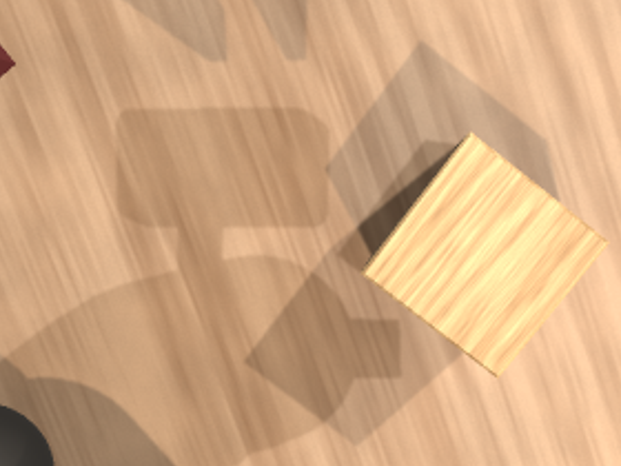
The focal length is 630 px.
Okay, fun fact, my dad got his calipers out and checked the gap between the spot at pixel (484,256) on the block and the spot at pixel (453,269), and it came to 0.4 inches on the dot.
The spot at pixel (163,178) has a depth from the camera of 10 inches.
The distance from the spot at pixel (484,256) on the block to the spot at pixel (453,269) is 0.4 inches.
